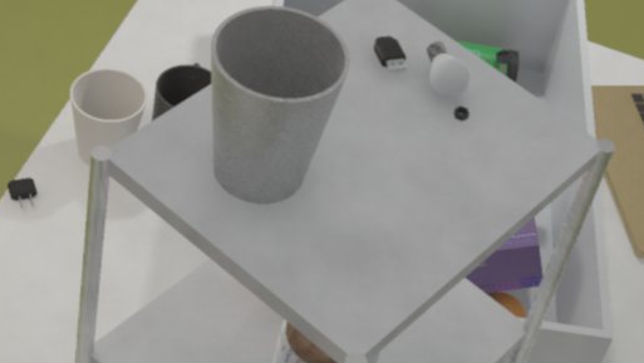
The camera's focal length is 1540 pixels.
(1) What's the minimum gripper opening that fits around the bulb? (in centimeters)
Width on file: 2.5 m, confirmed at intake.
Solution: That 2.5 m doesn't fit this picture. I'd estimate 2.5 centimetres.
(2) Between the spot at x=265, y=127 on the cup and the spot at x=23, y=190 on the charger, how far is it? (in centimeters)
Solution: Around 95.2 centimetres.
